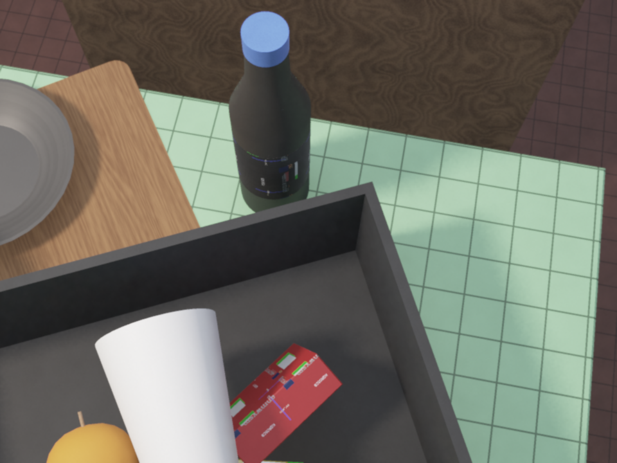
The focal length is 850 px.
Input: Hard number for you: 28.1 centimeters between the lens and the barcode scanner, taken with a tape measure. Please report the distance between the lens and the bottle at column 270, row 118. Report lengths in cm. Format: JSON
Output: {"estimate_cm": 58.5}
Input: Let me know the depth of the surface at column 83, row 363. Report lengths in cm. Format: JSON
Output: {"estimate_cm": 67.9}
